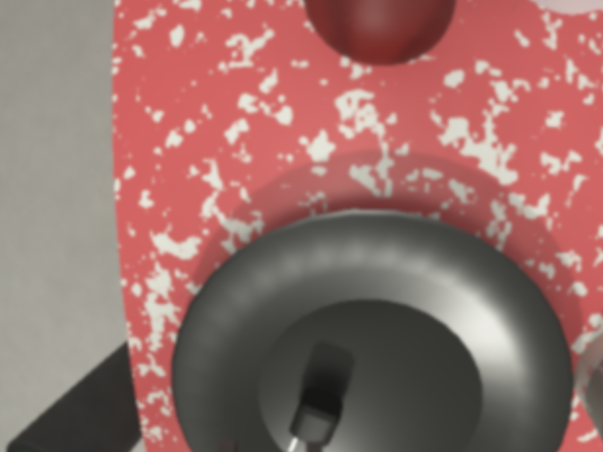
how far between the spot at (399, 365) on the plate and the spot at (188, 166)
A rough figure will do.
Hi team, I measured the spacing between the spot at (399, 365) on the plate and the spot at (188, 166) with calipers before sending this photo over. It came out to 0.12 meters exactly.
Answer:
0.12 meters
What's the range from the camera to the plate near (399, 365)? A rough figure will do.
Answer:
0.18 meters
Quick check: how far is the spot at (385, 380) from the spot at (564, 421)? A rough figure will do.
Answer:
0.08 meters
